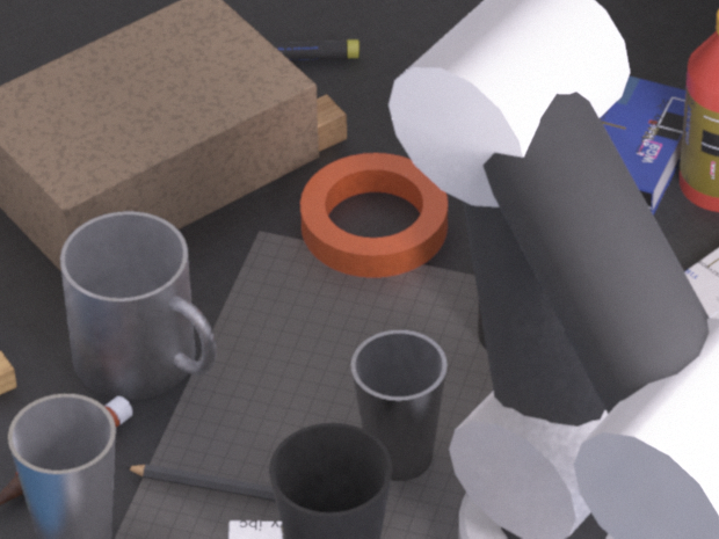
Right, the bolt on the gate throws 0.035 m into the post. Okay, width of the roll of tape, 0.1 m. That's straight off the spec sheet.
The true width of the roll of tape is 0.1 m.
